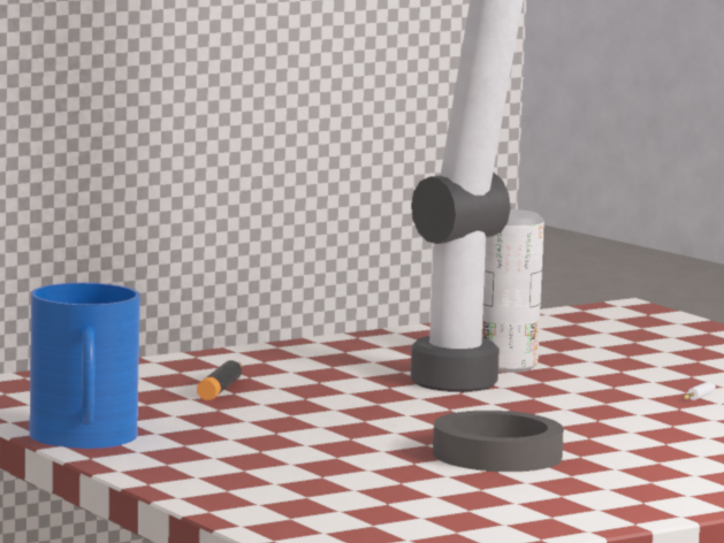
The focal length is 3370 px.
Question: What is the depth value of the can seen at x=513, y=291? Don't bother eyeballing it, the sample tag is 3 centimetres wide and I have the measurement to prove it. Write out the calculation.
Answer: Actual size ≈ 4.9 cm
Edges: (483, 289), (540, 292)
Size in the image = √((540 − 483)² + (292 − 289)²) = 57 px
Depth = focal length × actual size / size in the image = 3370 × 4.9 / 57 = 289.7 cm
